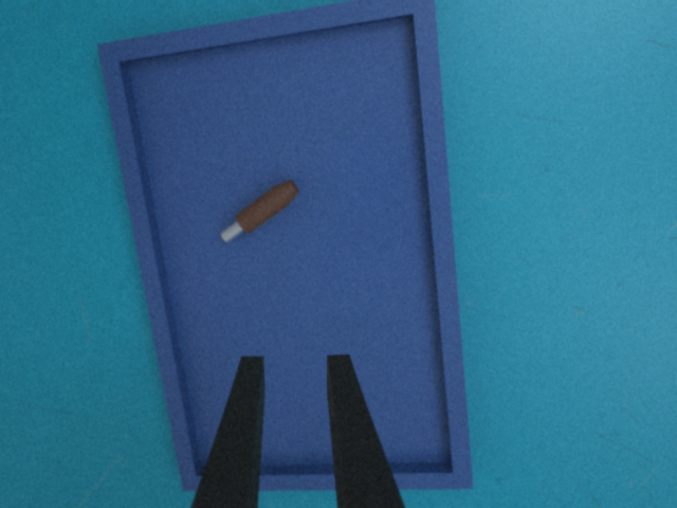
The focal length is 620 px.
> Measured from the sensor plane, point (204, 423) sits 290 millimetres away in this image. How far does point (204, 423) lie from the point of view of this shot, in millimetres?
That's given as 290 millimetres.
